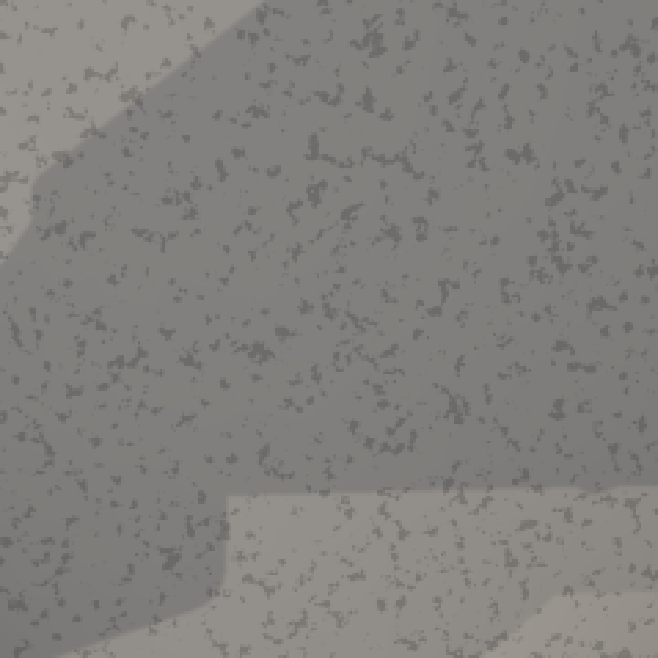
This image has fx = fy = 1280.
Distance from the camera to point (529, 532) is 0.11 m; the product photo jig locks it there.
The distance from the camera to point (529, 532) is 0.11 m.
